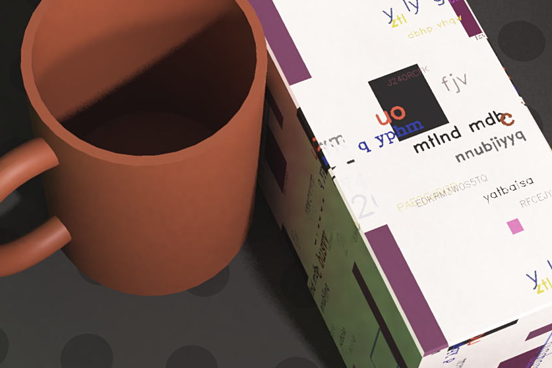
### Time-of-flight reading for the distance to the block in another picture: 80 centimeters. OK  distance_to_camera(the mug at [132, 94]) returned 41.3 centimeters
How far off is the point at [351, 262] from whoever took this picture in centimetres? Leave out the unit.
35.5

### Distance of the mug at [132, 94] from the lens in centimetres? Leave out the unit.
41.3

